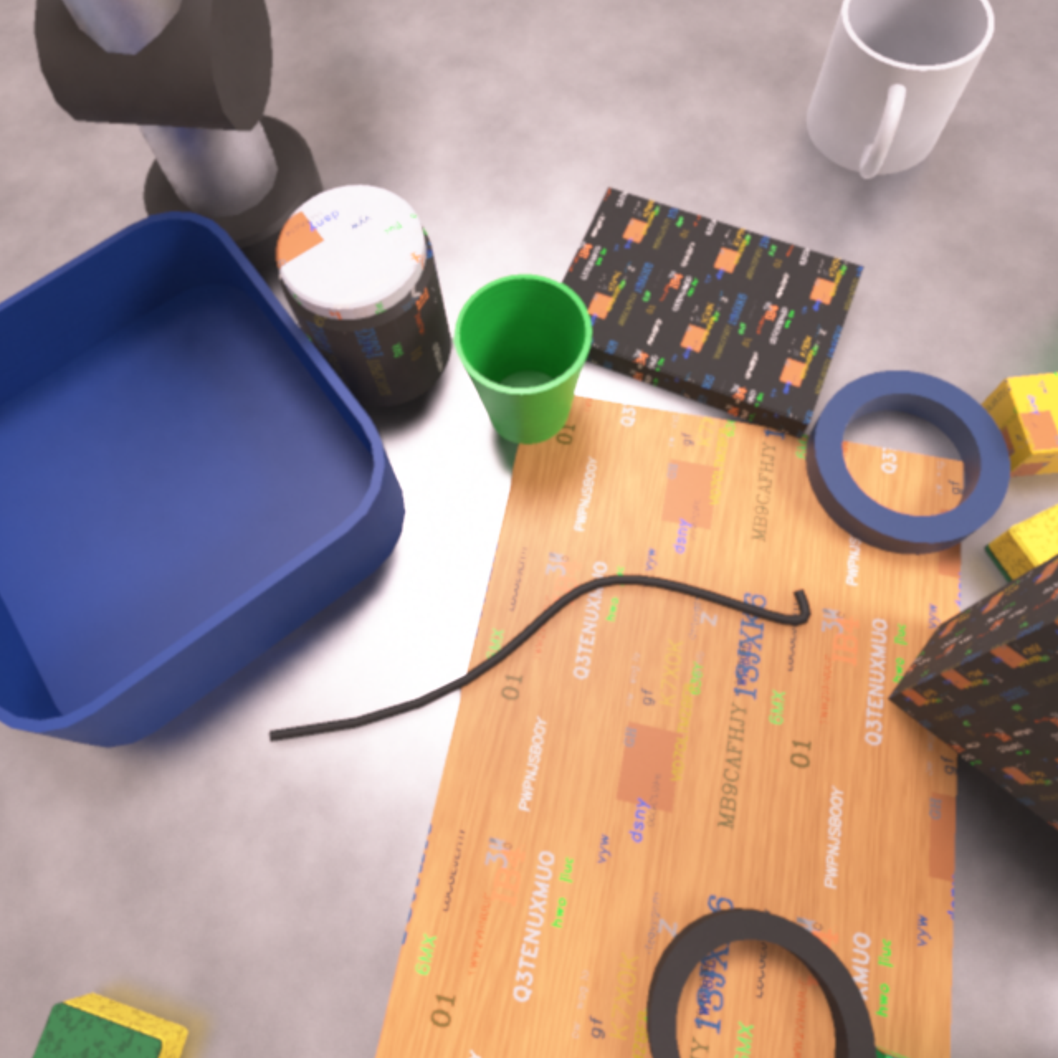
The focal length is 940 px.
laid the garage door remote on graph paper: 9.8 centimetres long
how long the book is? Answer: 17.1 centimetres
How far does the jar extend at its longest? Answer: 13.9 centimetres
